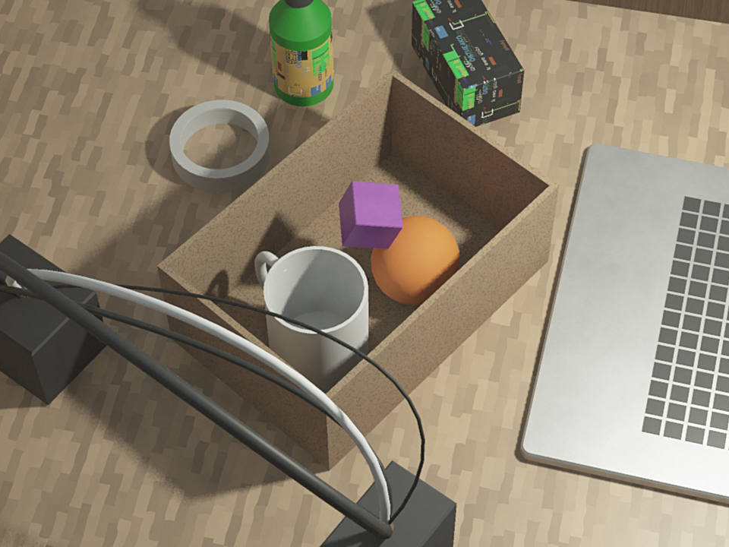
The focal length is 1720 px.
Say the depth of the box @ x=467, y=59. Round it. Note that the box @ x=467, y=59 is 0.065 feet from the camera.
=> Roughly 6 feet. The 0.065 feet figure must have the wrong number or unit.
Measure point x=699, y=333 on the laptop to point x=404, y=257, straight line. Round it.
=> 1 foot
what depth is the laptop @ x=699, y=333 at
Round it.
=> 5 feet
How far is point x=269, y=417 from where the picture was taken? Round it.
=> 5 feet
